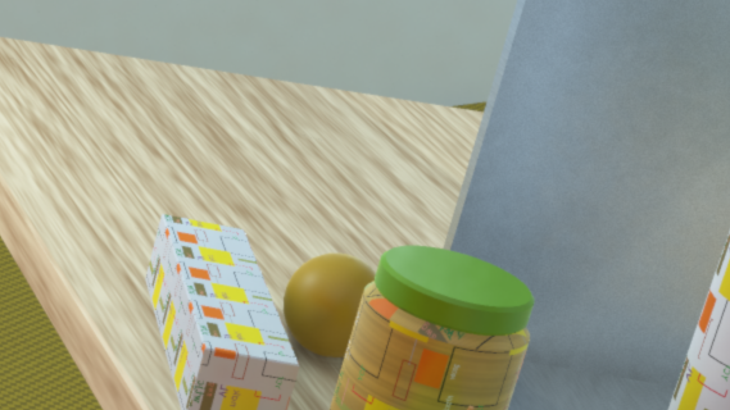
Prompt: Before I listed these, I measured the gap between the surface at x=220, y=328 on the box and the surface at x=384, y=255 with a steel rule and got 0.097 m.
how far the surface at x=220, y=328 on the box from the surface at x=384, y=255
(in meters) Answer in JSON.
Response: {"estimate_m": 0.097}

